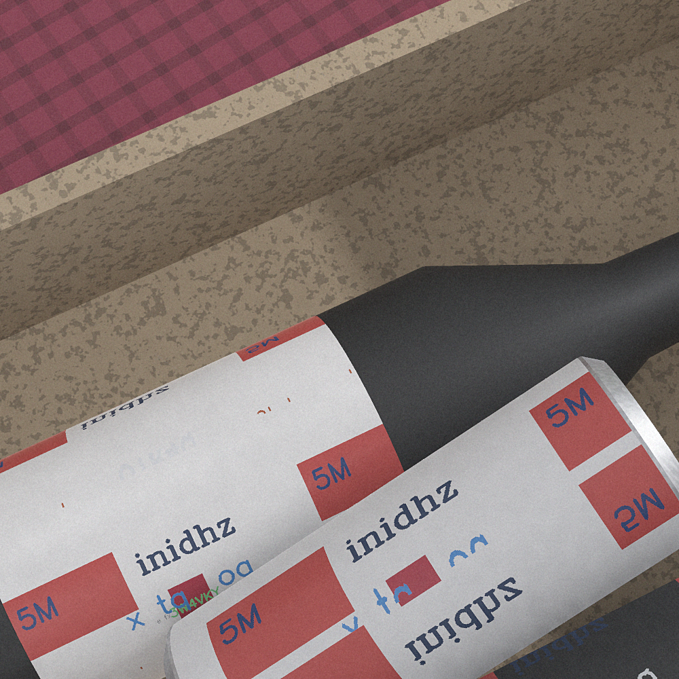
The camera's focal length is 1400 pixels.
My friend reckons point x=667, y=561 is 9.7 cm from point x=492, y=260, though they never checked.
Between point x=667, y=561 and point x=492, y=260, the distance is 11.4 cm.
